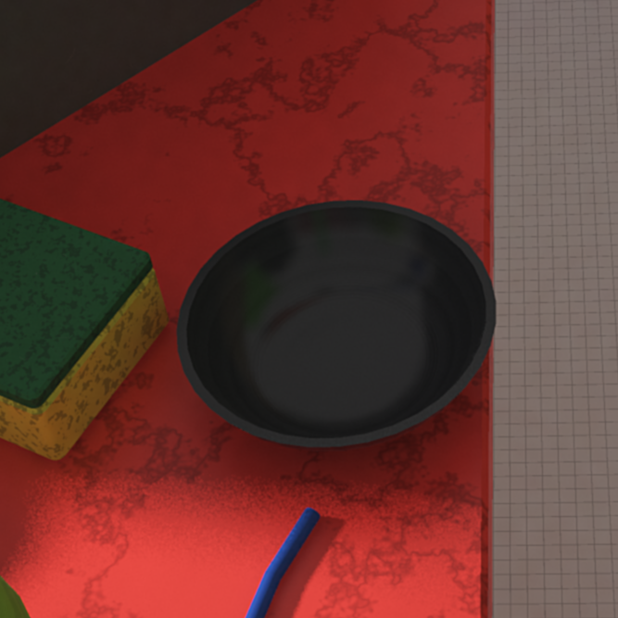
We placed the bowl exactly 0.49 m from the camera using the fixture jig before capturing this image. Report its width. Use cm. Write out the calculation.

Depth = 49.0 cm (your figure)
Edge pixels: (177, 325), (495, 325)
Apparent span = 495 - 177 = 318 px
Focal length ≈ 1670 px
Actual span = depth × apparent span / focal length = 49.0 × 318 / 1670 = 9.3 cm
